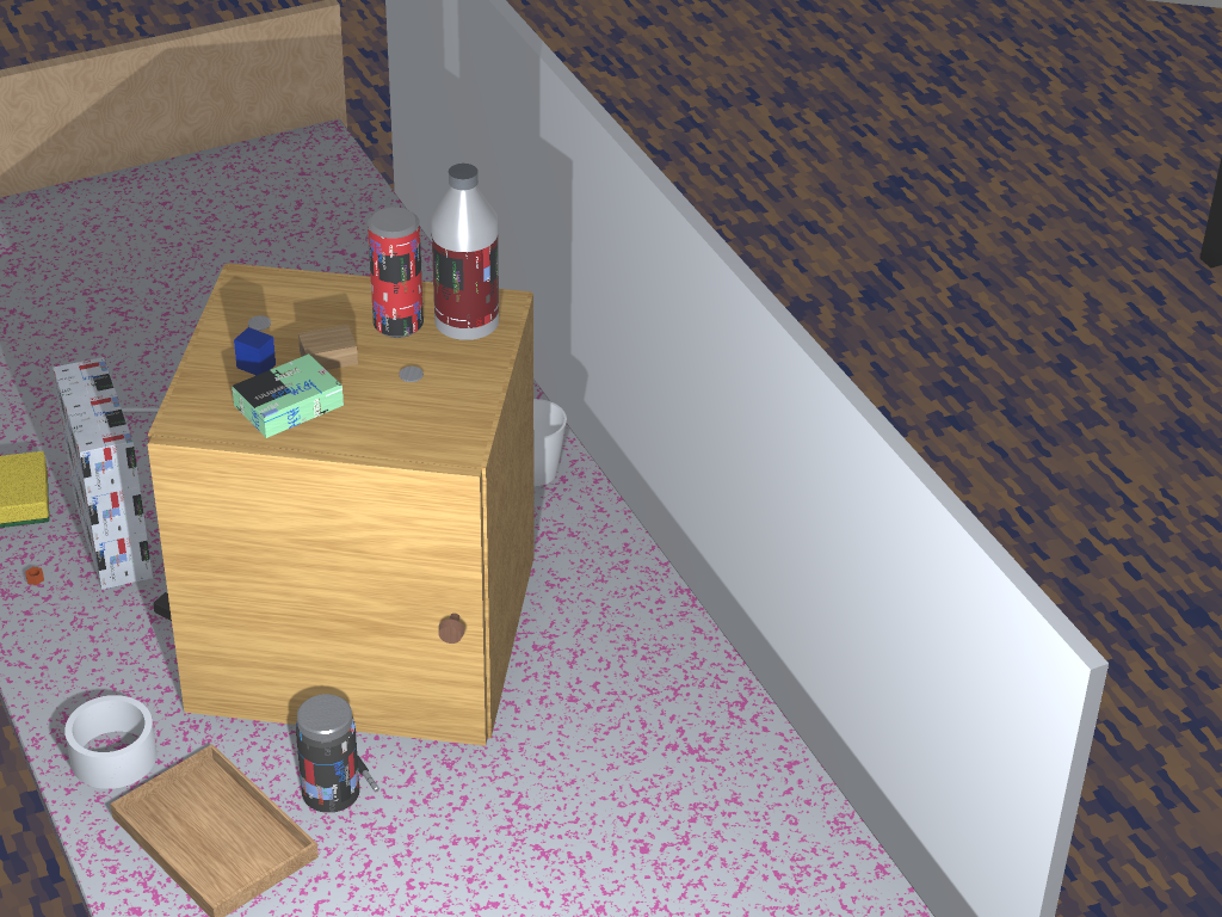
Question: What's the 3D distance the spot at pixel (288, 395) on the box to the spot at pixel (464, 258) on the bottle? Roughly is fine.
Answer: 0.2 metres.

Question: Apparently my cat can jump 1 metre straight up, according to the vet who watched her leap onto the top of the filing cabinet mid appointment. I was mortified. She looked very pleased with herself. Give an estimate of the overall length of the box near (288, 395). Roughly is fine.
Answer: 0.1 metres.

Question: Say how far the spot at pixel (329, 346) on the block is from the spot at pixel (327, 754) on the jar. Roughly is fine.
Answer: 0.4 metres.

